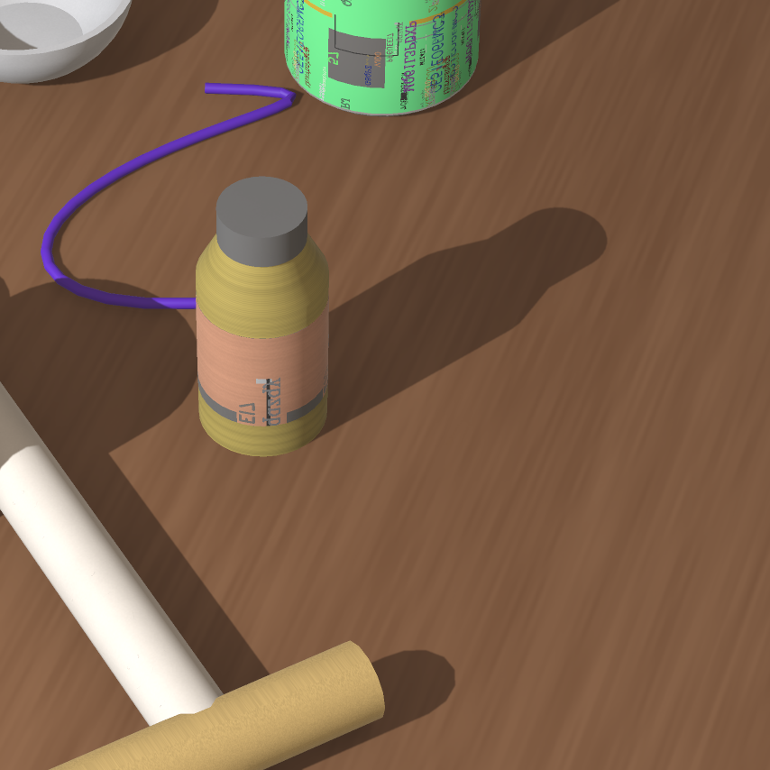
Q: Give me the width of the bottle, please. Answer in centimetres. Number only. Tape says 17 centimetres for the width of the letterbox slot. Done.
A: 4.4
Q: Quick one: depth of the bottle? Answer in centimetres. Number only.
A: 117
